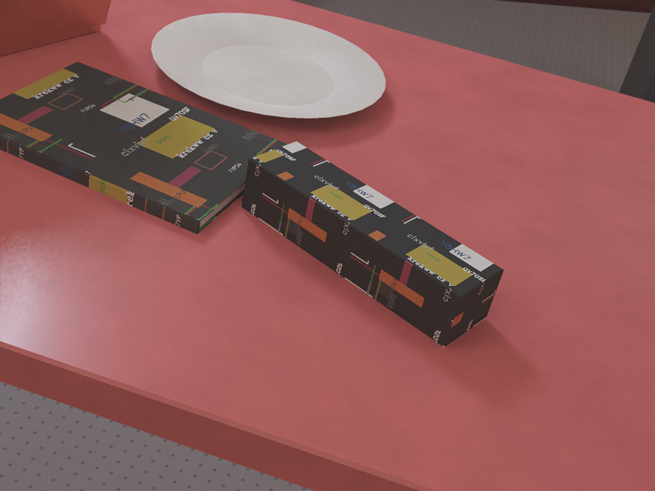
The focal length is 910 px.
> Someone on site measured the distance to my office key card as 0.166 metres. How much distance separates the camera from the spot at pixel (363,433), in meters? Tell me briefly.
Approximately 0.483 metres.
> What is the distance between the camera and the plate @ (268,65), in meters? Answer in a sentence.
Its depth is about 0.825 metres.
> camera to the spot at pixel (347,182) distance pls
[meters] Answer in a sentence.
I'd estimate 0.611 metres.
